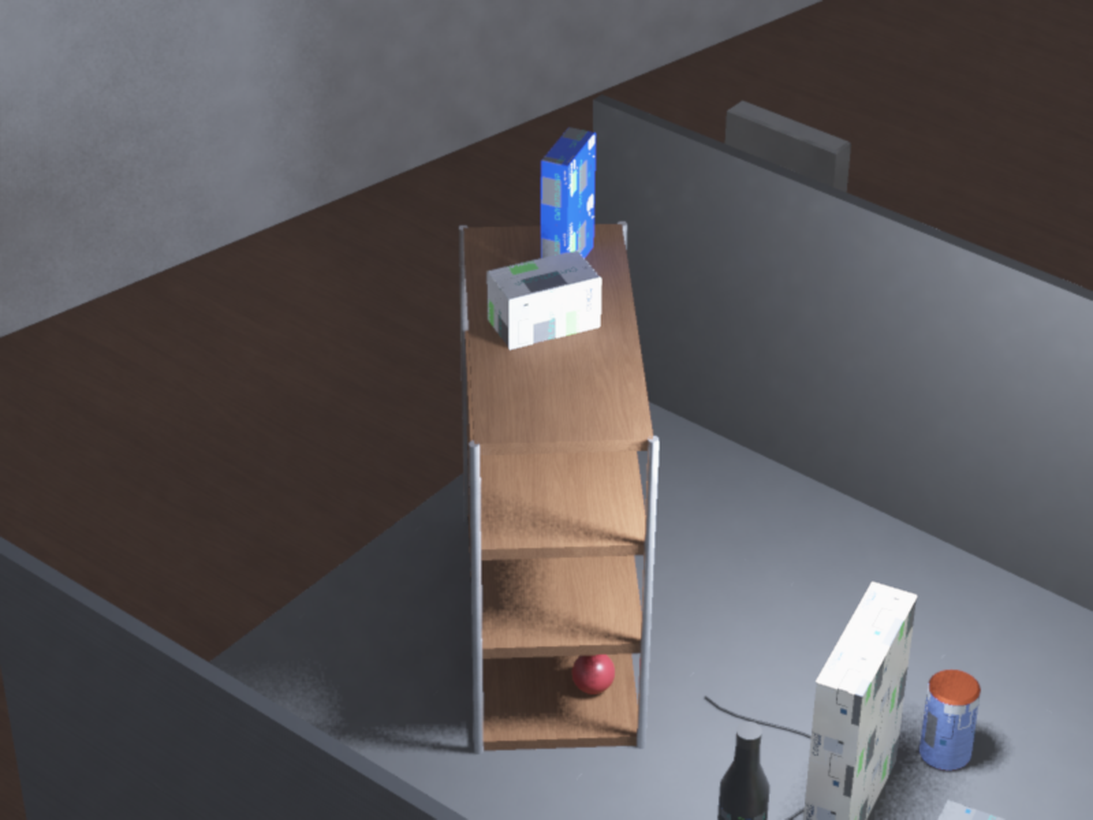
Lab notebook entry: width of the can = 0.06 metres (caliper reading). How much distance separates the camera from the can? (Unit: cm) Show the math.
Real size = 6.0 cm, as given
Endpoints: (924, 716), (974, 723)
Size in the image = sqrt((974 - 924)^2 + (723 - 716)^2) = 50 px
Focal length ≈ 2490 px
Depth = focal length * real size / size in the image = 2490 * 6.0 / 50 = 298.8 cm
